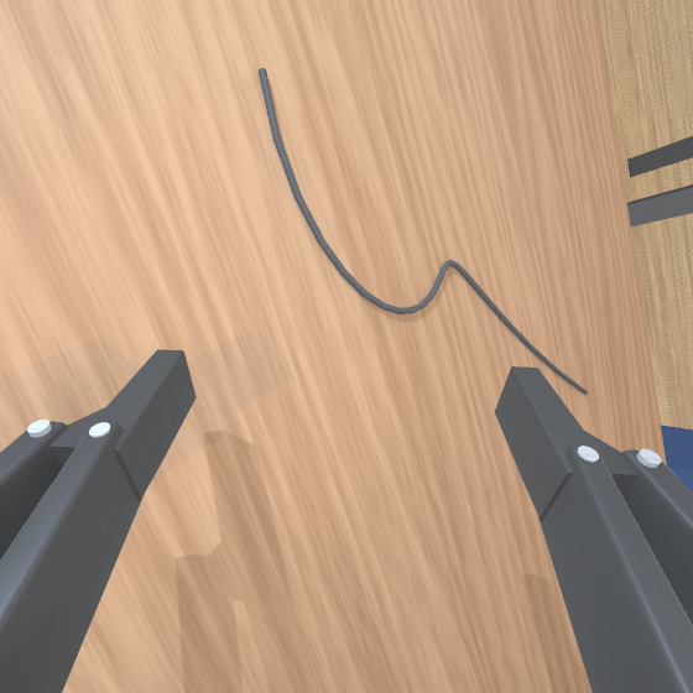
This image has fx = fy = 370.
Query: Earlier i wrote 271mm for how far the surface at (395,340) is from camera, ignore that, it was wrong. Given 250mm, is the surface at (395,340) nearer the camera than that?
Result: yes
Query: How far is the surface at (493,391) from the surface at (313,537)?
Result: About 149mm, straight-line.
